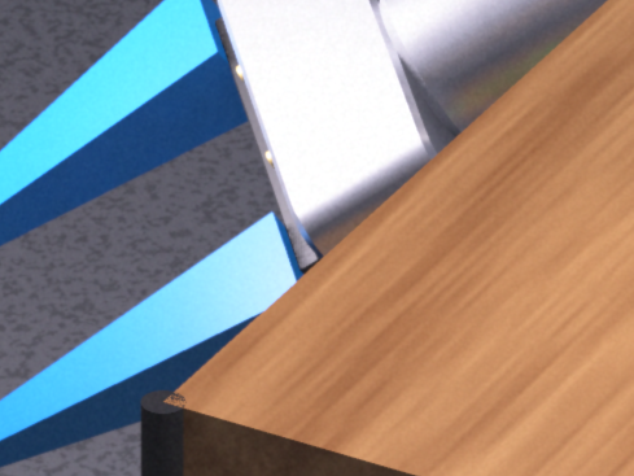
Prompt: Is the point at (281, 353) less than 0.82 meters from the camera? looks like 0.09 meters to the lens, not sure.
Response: Nope

